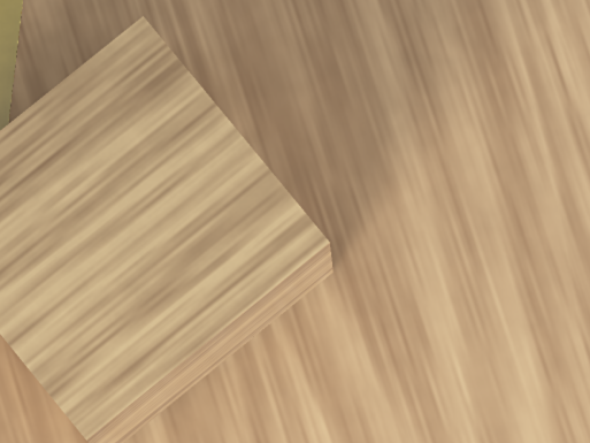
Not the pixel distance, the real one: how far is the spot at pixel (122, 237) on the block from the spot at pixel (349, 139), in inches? 2.2 in.
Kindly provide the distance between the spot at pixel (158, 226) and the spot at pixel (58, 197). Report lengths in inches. 0.6 in.
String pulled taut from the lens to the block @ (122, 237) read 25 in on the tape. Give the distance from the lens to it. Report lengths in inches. 25 in.
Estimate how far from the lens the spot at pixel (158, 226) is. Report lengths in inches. 25 in.
